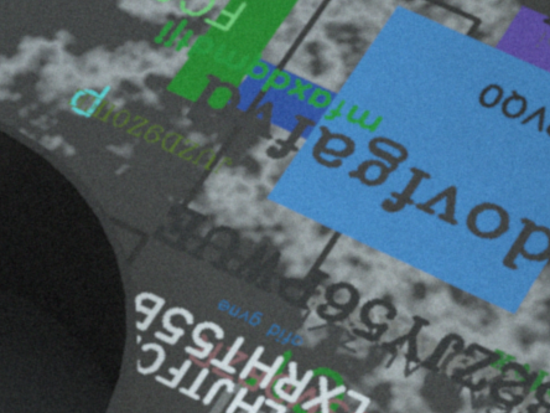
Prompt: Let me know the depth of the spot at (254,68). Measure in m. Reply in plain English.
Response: The camera is separated from the spot at (254,68) by 1.14m.

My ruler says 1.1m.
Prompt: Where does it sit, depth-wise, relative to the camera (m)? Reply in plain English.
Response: The spot at (254,68) has a depth from the camera of 1.1m.

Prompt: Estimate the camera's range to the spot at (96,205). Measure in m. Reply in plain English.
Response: The camera is separated from the spot at (96,205) by 0.96m.

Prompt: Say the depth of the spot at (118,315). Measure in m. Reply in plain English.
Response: The camera is separated from the spot at (118,315) by 0.98m.

